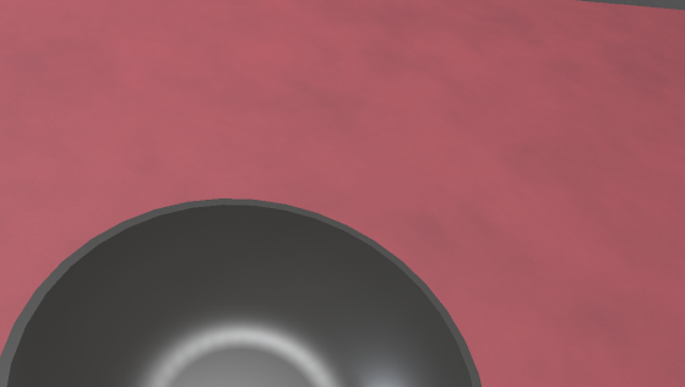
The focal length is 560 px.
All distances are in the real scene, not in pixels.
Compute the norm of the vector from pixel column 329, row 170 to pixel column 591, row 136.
About 0.184 meters
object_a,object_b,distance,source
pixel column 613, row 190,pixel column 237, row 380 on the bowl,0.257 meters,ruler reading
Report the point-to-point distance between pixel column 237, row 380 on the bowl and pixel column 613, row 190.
0.257 meters
